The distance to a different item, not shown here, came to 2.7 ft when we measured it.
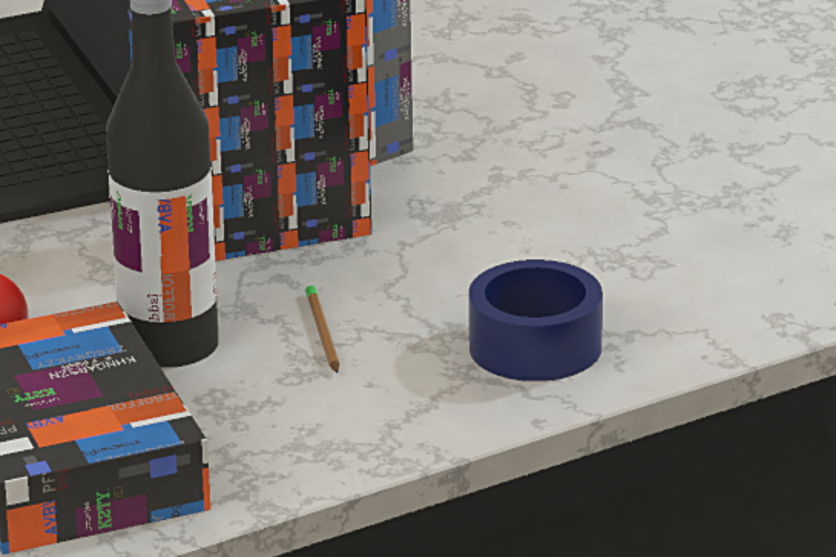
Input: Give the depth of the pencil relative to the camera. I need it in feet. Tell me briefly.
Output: 10.6 ft.
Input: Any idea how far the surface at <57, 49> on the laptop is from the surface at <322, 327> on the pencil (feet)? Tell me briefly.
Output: approx 1.7 ft
